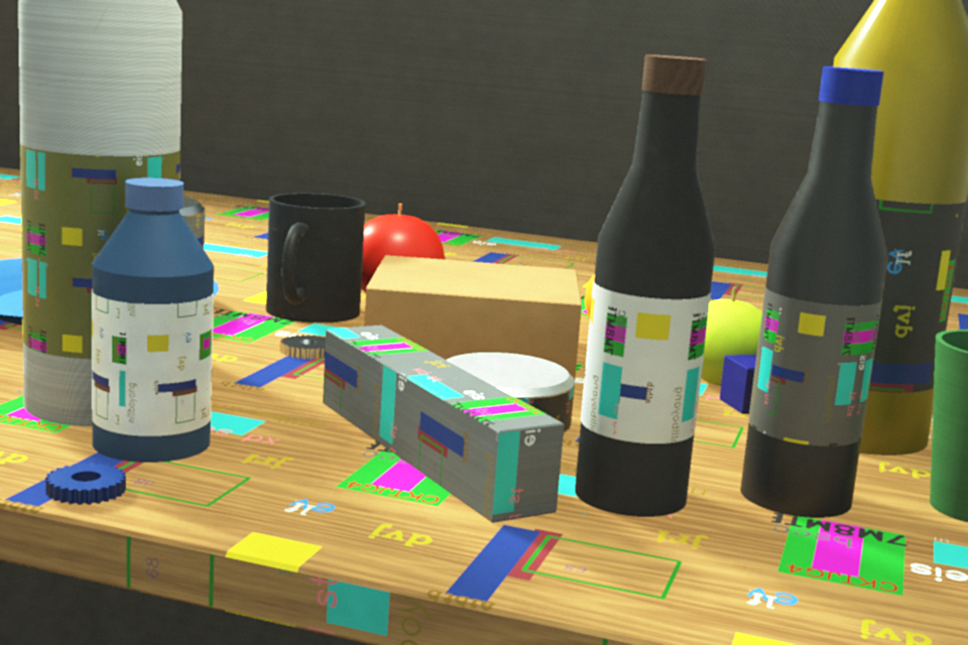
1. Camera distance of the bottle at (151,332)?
Approximately 68.7 cm.
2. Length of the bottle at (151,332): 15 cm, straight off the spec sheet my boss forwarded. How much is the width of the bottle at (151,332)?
6.2 cm
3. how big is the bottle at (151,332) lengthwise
15 cm.
